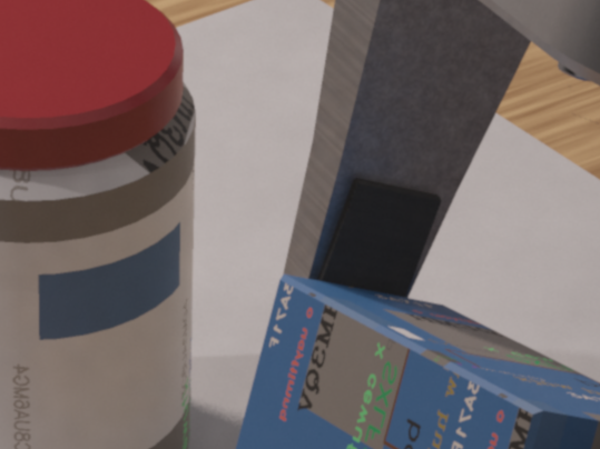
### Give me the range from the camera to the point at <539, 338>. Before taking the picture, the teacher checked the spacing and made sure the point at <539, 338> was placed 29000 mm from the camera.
I think there's been a mix-up: it looks like 931 mm, not 29000 mm.

